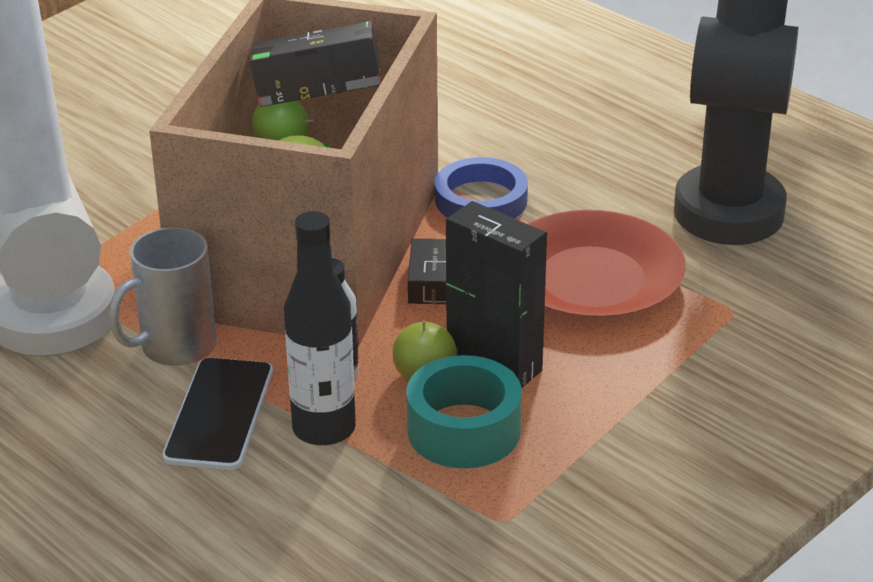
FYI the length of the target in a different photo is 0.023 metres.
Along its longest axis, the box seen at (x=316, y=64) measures 0.13 metres.
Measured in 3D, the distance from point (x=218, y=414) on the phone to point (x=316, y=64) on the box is 0.38 metres.
